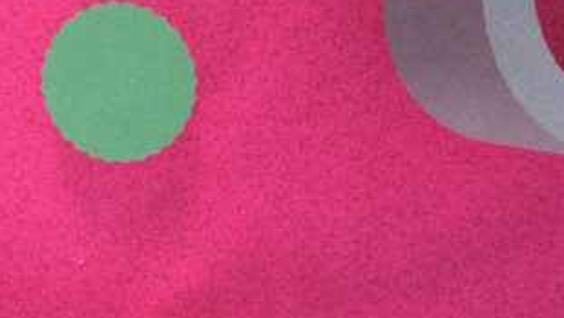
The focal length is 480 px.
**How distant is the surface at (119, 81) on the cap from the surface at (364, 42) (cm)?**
7.9 centimetres

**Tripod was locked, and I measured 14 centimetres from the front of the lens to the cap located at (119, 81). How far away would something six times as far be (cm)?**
84 centimetres

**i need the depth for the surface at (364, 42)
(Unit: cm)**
17 centimetres

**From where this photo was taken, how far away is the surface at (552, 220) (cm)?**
19.6 centimetres

